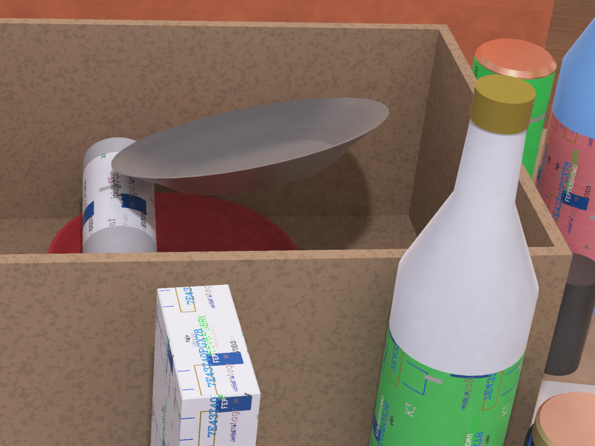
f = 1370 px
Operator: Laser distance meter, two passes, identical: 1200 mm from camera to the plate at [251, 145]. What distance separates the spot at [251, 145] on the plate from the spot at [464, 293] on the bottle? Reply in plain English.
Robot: Straight-line distance, the spot at [251, 145] on the plate to the spot at [464, 293] on the bottle: 386 mm.
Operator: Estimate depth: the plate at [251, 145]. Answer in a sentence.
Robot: Seen from the camera, the plate at [251, 145] lies at a depth of 1200 mm.
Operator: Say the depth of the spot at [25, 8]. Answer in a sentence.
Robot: Measured from the camera, the spot at [25, 8] is 1845 mm away.
